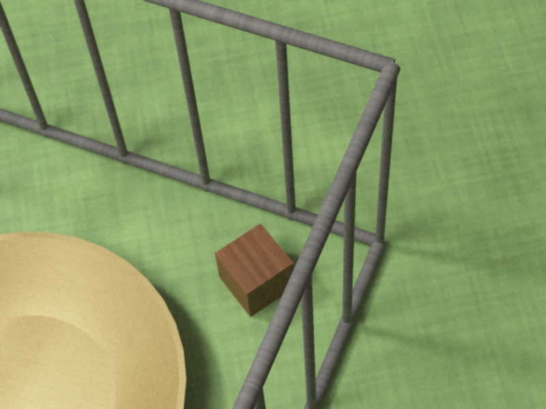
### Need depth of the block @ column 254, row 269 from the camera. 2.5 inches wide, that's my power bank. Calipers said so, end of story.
approx. 21.7 inches

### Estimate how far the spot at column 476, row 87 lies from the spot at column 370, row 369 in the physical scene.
approx. 6.7 inches

